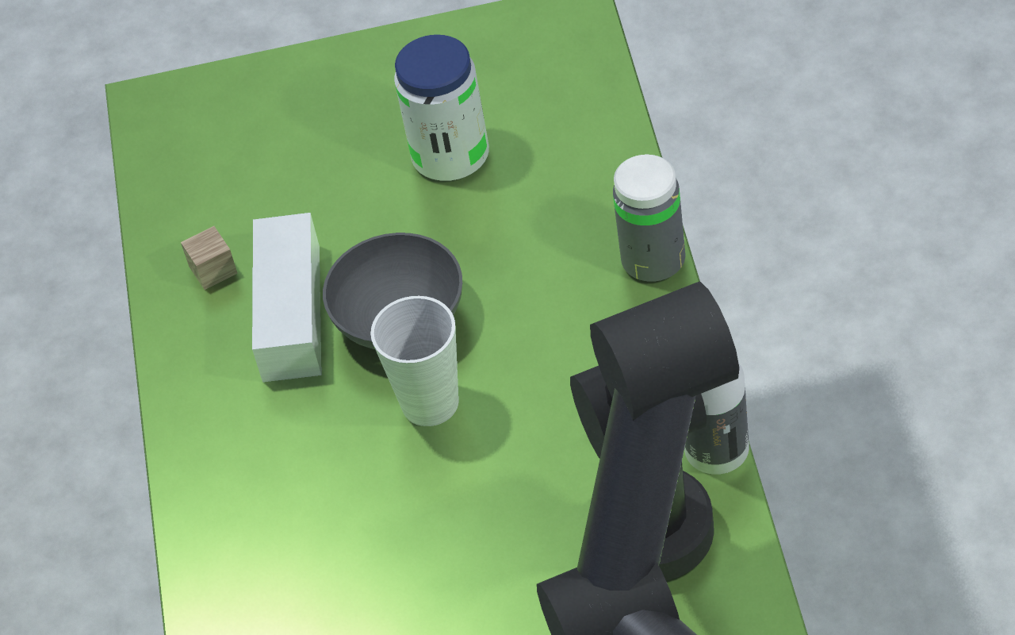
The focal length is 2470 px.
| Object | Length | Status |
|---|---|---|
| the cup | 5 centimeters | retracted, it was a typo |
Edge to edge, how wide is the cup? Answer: 7 centimeters.
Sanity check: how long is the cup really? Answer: 12 centimeters.
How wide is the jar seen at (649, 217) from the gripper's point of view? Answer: 6 centimeters.
